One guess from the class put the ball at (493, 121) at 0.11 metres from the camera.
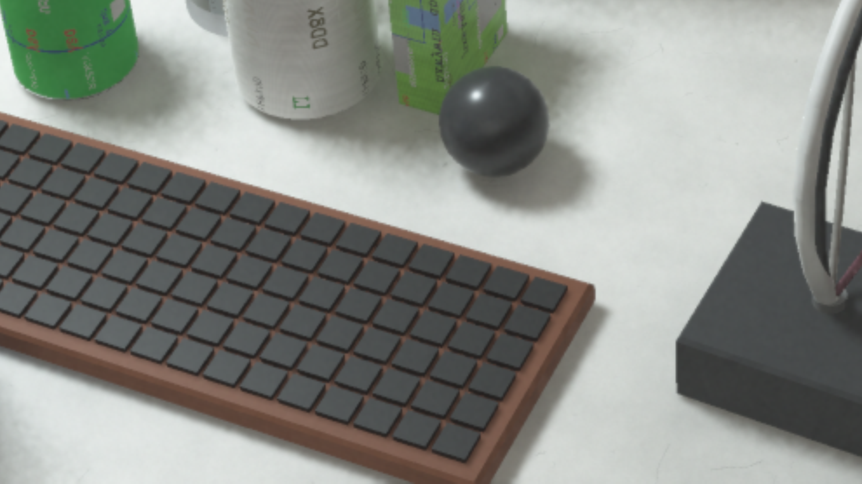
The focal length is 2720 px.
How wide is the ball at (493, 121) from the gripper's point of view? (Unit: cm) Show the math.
Depth ≈ 129.8 cm
Edge pixels: (439, 121), (549, 121)
Span in the image = 549 - 439 = 110 px
Physical span = depth · span in the image / focal length = 129.8 · 110 / 2720 = 5.2 cm
